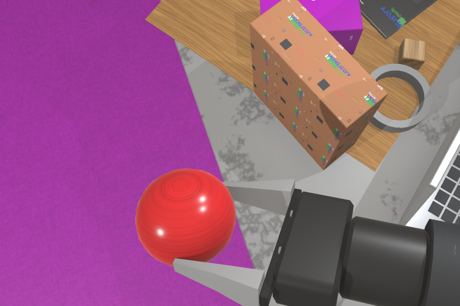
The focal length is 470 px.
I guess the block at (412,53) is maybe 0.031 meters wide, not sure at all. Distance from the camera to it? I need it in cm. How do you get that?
Real size ≈ 3.7 cm
Edge pixels: (398, 52), (425, 56)
Size in the image = √((425 - 398)² + (56 - 52)²) = 27 px
Depth = focal length · real size / size in the image = 470 · 3.7 / 27 = 64.4 cm
